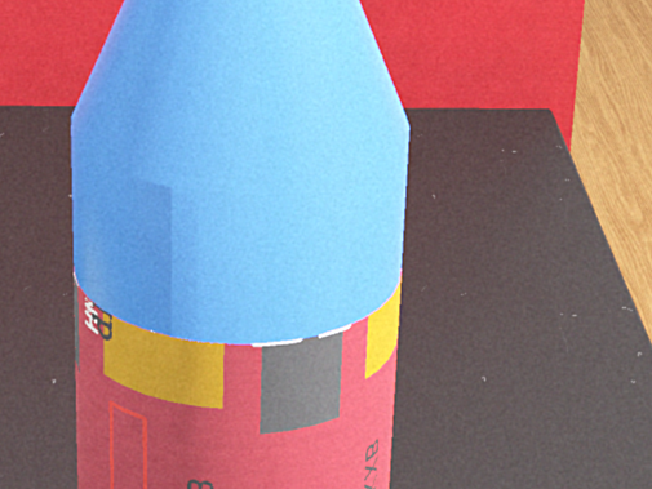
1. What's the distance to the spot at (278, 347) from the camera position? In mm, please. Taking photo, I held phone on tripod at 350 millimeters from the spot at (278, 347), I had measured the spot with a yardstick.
350 millimeters.
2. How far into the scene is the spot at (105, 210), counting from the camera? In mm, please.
348 millimeters.
